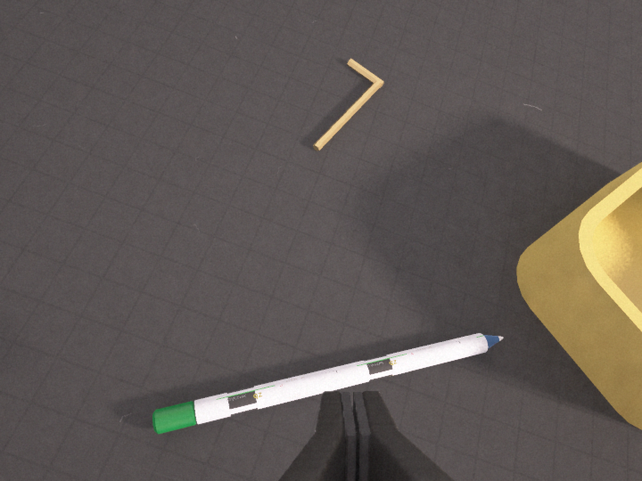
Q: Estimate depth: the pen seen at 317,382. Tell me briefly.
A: Approximately 16.9 cm.
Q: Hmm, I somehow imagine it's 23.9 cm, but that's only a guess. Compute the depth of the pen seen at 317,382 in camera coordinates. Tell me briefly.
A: It's 16.9 cm away.
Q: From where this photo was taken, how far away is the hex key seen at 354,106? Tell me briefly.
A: I'd say 23.1 cm.
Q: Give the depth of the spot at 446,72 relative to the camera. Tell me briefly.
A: That's 25.8 cm.
